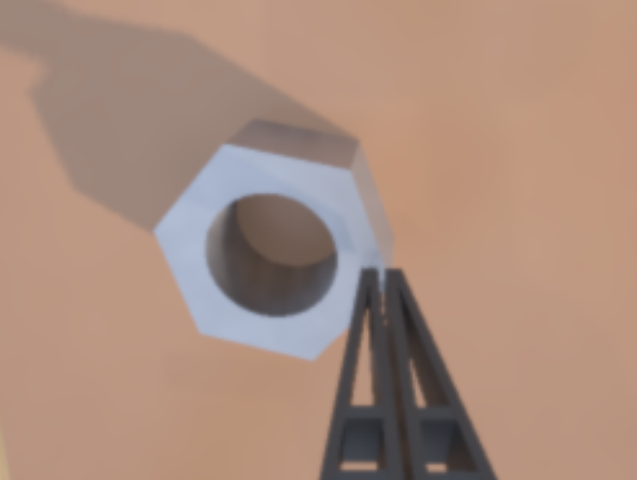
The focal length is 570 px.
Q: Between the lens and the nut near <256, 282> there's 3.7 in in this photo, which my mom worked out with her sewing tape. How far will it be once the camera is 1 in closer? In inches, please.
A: 2.7 in
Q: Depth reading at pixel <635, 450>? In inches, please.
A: around 4.2 in
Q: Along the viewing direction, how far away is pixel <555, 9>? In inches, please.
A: around 3 in
